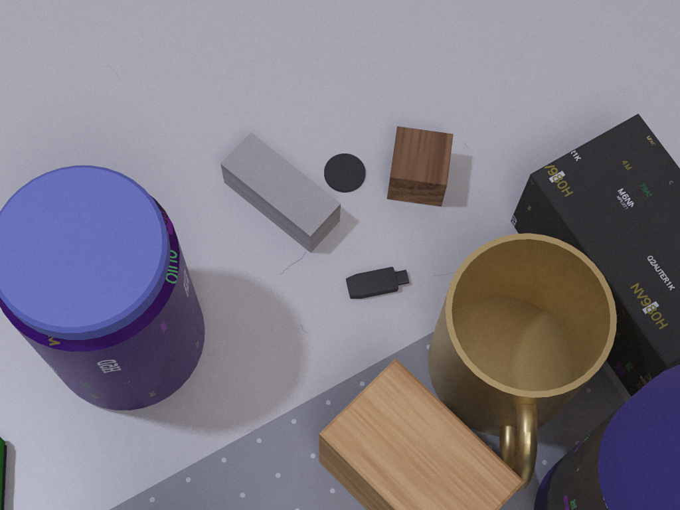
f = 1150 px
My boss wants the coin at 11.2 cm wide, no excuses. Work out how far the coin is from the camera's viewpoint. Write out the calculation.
Physical size ≈ 2.4 cm
Edge pixels: (324, 172), (365, 172)
Size in the image = 365 − 324 = 41 px
Depth = focal length × physical size / size in the image = 1150 × 2.4 / 41 = 67.3 cm
